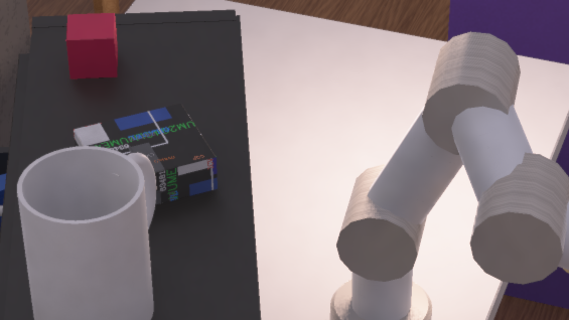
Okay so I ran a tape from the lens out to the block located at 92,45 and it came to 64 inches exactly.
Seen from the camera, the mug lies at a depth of 51 inches.
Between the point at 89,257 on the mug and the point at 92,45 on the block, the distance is 15 inches.
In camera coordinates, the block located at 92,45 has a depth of 64 inches.
